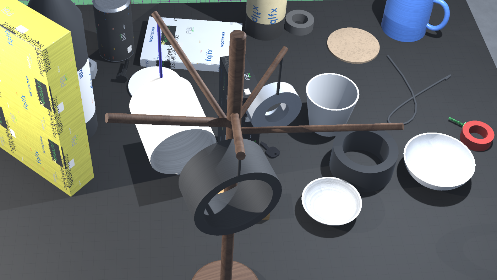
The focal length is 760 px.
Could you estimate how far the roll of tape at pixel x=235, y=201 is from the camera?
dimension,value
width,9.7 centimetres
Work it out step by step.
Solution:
Real span = 9.7 cm (from the question)
Edges: (187, 207), (270, 165)
Apparent span = √((270 - 187)² + (207 - 165)²) = 93 px
Distance = focal length · real span / apparent span = 760 · 9.7 / 93 = 79.3 cm
